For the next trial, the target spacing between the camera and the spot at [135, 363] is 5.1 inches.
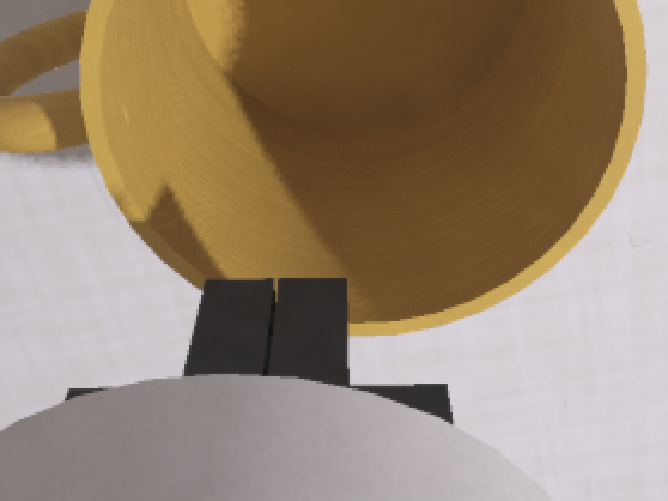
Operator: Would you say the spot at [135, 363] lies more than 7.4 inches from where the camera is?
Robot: yep
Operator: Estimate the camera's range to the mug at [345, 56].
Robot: Depth: 8.9 inches.
